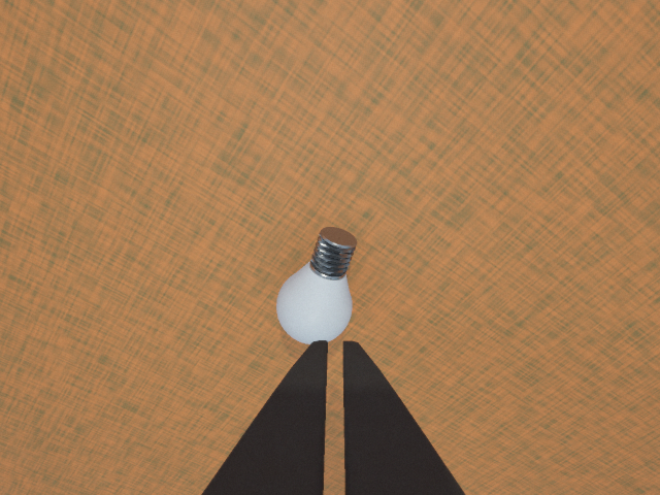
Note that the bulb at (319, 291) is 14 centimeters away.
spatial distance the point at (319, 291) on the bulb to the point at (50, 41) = 11.3 centimeters
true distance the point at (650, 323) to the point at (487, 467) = 11 centimeters
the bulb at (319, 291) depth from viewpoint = 14 centimeters
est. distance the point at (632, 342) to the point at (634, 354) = 0.7 centimeters
